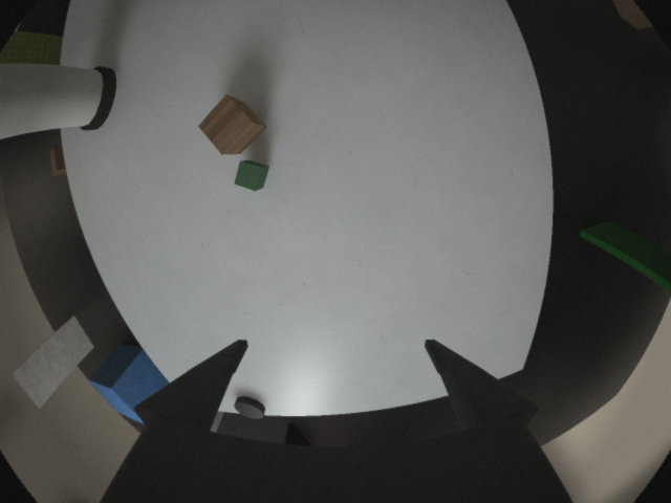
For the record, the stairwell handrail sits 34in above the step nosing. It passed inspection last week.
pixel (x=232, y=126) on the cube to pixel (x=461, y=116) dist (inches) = 8
